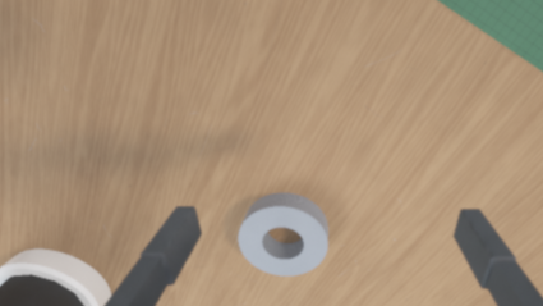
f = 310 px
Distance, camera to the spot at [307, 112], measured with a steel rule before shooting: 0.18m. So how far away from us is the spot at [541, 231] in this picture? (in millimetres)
181mm

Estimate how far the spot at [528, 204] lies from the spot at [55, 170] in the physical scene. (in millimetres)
316mm

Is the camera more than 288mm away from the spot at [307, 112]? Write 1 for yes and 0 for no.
0

